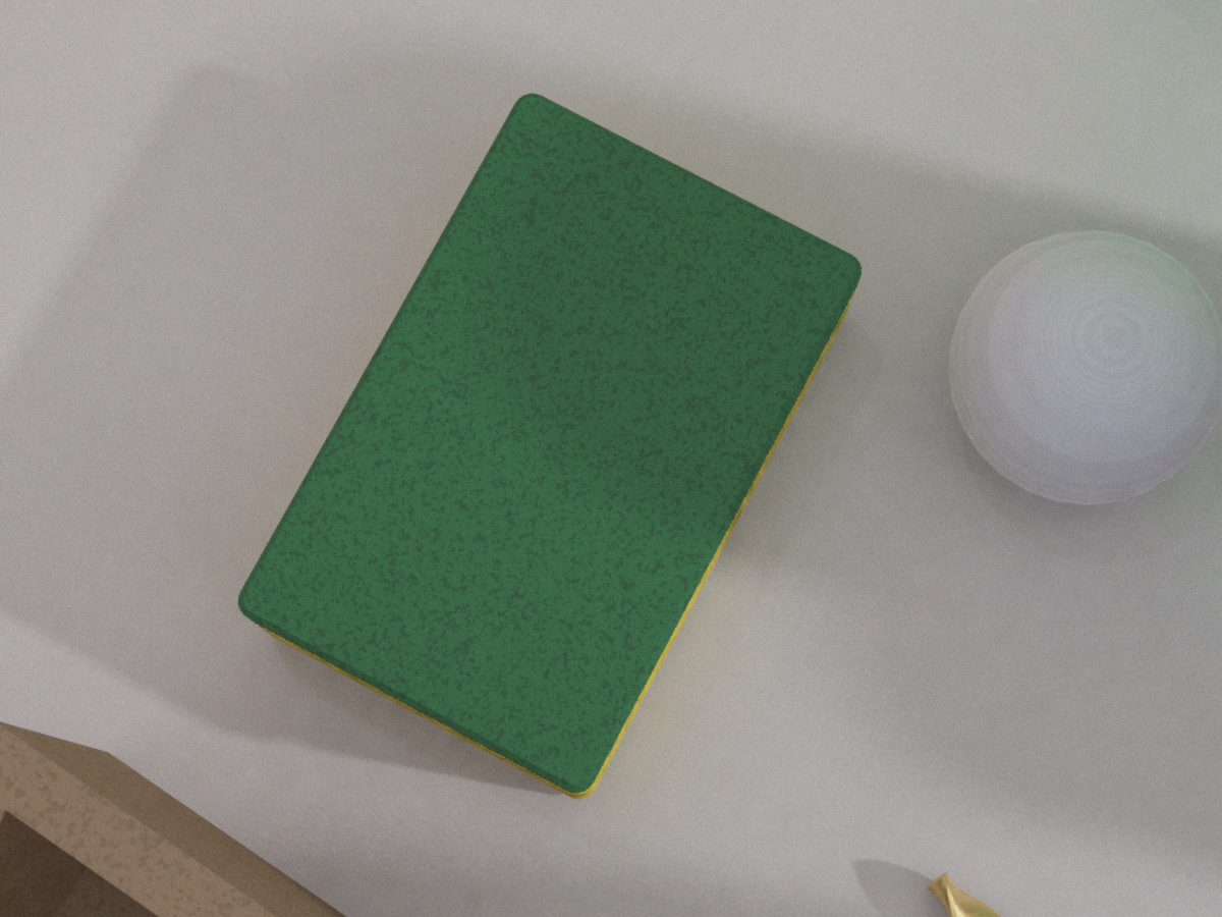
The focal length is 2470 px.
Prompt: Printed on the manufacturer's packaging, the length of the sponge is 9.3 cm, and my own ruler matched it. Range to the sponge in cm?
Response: 37.5

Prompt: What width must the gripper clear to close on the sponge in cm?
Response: 6.1

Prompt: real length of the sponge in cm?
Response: 9.3

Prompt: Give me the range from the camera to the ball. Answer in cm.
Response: 36.4

